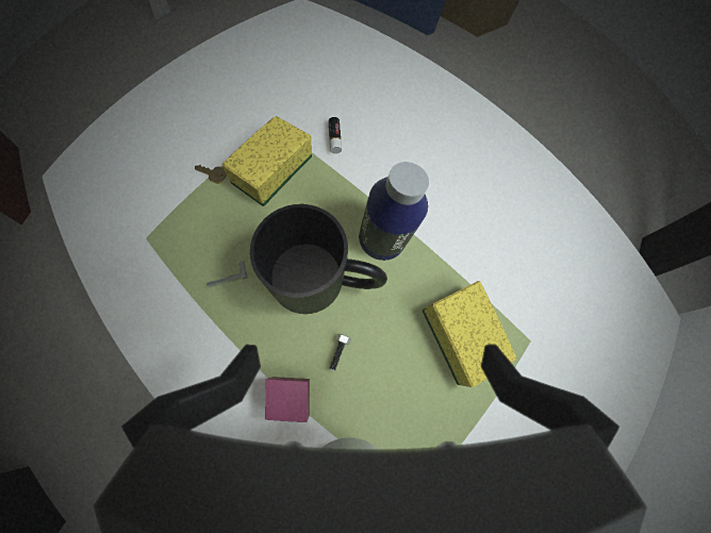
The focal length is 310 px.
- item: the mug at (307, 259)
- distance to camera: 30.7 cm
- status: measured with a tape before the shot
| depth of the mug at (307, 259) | 30.7 cm |
